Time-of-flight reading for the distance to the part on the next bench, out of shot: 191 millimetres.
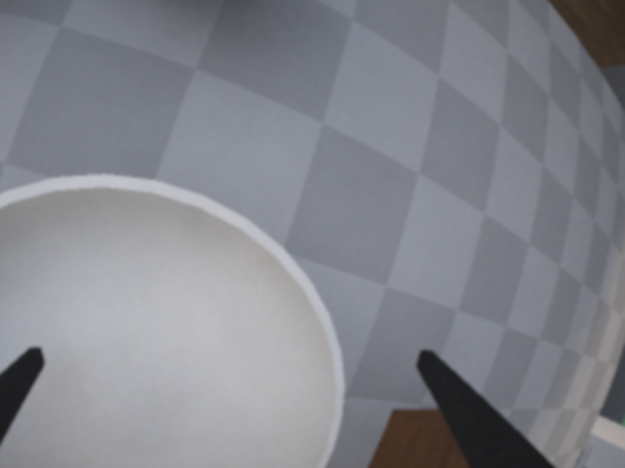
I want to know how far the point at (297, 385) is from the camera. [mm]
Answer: 128 millimetres
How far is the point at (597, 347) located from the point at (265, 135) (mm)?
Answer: 391 millimetres
